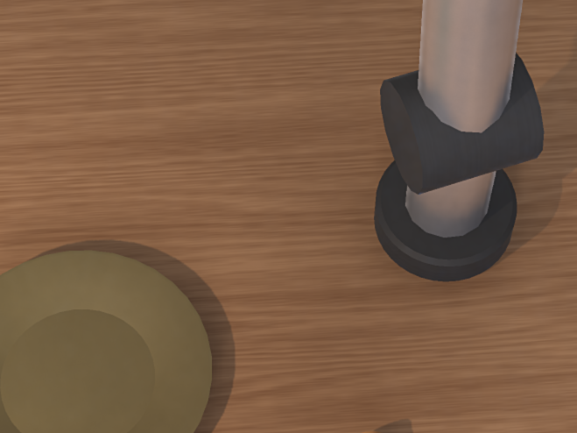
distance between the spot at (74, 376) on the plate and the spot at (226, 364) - 4.6 inches.
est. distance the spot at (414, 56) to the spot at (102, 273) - 13.2 inches.
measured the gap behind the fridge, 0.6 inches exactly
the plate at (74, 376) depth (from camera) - 50 inches.
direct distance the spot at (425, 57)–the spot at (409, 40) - 12.1 inches.
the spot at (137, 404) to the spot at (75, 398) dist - 1.9 inches.
